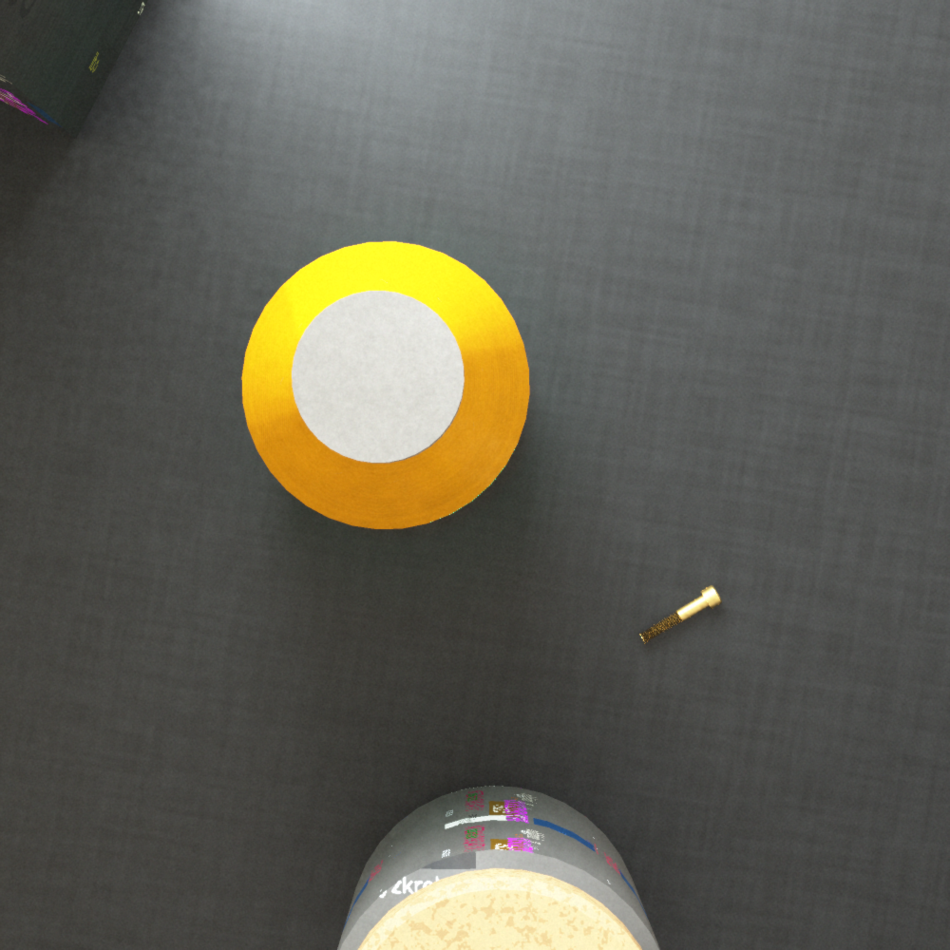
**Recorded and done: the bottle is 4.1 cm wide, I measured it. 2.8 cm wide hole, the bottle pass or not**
No.

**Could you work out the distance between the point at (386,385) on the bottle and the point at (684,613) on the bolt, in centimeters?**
The distance from the point at (386,385) on the bottle to the point at (684,613) on the bolt is 12.7 cm.

